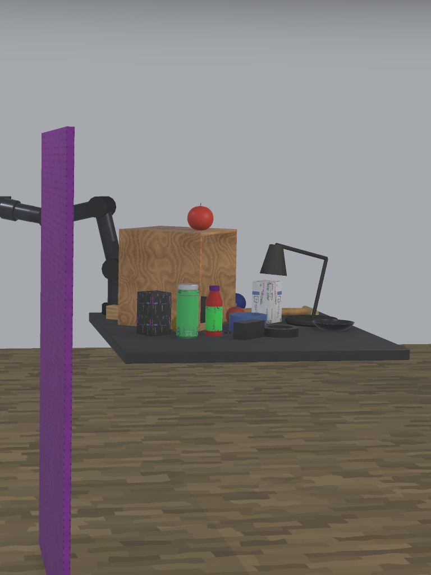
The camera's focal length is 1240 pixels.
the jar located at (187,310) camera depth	3.47 m
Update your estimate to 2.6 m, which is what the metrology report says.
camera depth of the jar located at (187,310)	2.6 m
